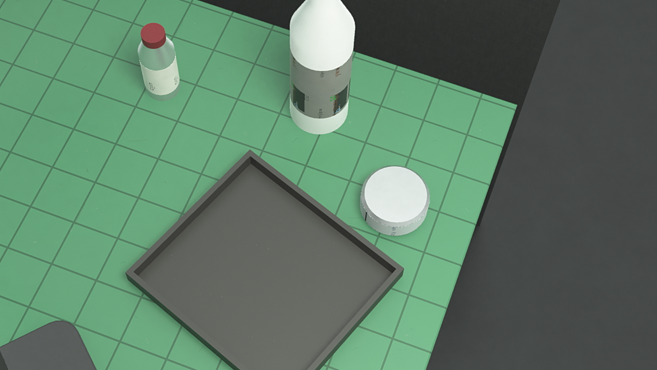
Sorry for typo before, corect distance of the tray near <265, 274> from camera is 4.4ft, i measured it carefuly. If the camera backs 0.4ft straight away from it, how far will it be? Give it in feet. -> 4.8ft
